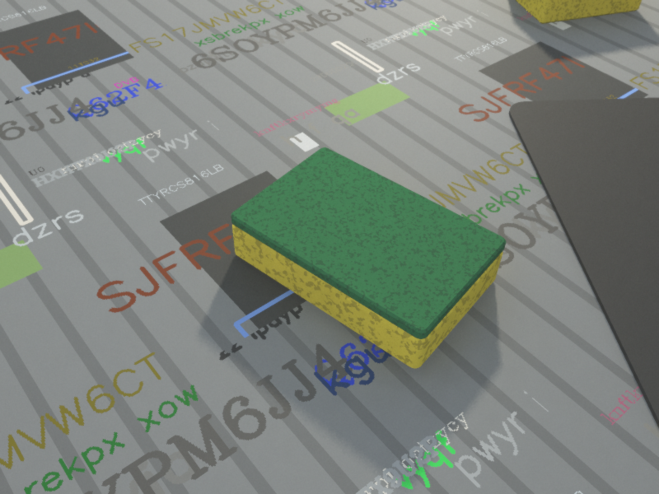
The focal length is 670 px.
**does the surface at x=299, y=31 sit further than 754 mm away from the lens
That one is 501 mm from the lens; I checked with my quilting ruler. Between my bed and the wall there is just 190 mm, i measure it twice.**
No

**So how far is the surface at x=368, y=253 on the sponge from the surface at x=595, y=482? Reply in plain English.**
I get 129 mm.

